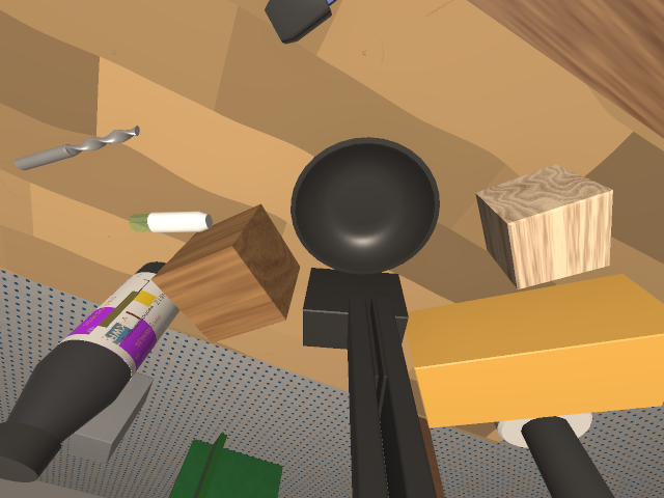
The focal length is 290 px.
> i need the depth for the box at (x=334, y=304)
About 0.196 m
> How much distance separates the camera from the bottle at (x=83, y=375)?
About 0.157 m
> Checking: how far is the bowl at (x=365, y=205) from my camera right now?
About 0.198 m
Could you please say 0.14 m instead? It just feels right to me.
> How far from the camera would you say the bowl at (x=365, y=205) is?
About 0.198 m
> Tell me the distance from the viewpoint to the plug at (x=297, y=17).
About 0.137 m
